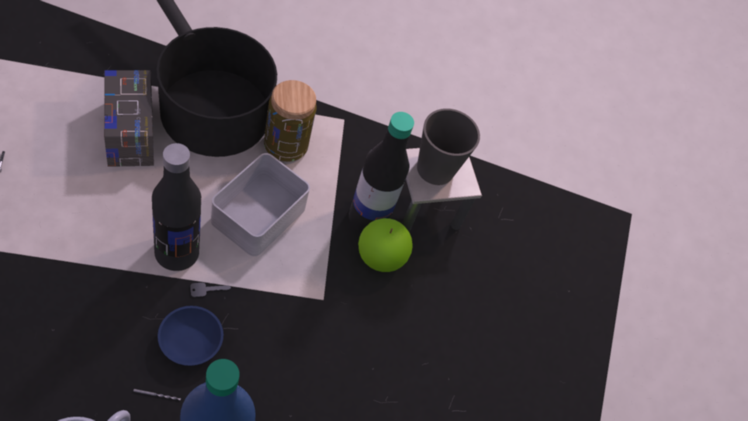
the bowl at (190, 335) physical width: 8.1 centimeters
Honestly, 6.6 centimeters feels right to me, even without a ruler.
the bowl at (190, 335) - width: 8.1 centimeters
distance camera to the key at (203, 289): 116.5 centimeters
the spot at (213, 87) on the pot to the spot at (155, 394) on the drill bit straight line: 49.4 centimeters
